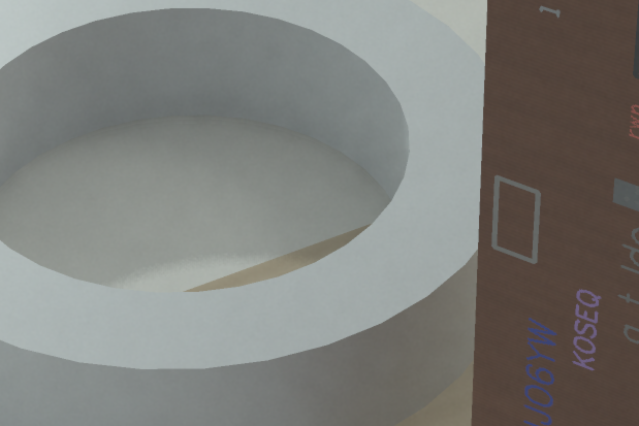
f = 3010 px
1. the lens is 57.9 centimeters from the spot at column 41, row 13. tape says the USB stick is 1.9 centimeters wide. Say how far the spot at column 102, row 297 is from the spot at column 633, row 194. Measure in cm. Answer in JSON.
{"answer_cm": 13.6}
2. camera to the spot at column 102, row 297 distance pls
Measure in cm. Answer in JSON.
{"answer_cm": 51.6}
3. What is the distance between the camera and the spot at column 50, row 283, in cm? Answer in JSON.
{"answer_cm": 51.9}
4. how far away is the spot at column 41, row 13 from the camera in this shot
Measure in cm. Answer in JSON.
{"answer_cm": 57.9}
